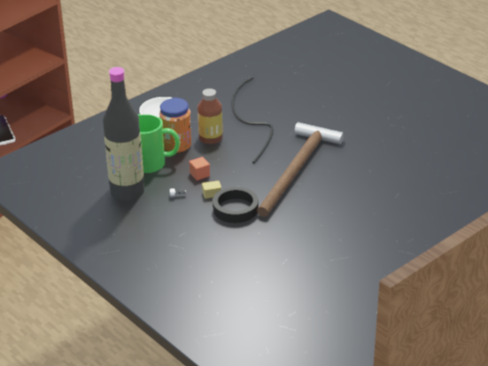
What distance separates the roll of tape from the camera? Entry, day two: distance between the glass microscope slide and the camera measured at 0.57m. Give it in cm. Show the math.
Physical size ≈ 9.5 cm
Endpoints: (213, 205), (258, 205)
Size in pixels = 258 - 213 = 45 px
Focal length ≈ 1180 px
Distance from the camera = focal length · physical size / size in pixels = 1180 · 9.5 / 45 = 249.1 cm
